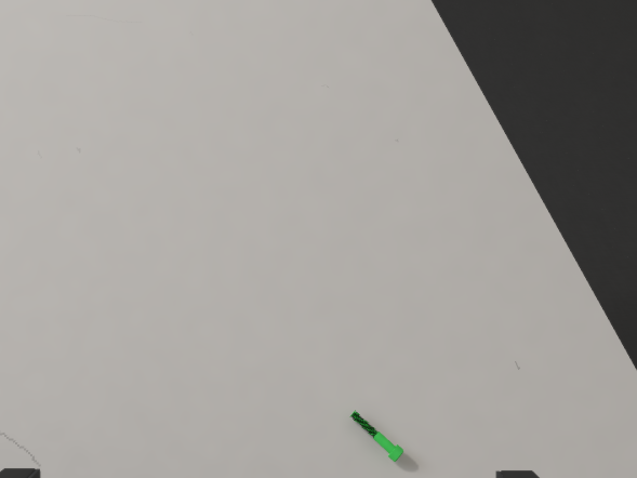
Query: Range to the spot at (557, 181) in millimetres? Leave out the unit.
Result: 1387
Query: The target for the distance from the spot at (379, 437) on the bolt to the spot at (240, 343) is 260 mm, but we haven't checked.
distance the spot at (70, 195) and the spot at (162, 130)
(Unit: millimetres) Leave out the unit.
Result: 51
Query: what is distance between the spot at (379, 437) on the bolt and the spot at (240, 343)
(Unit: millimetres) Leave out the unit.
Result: 53
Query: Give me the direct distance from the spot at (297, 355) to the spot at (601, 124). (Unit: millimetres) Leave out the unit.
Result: 1673
